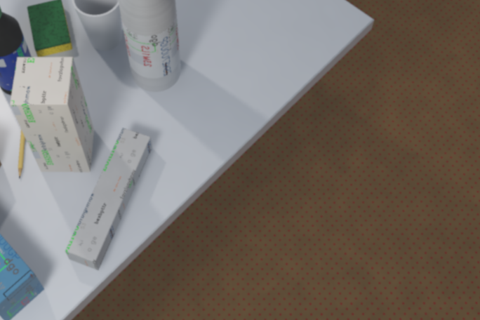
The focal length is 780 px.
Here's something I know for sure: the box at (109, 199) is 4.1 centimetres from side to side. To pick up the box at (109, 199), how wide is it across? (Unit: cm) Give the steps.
Physical size = 4.1 cm (your figure)
No estimate is needed, so the answer is 4.1 cm.
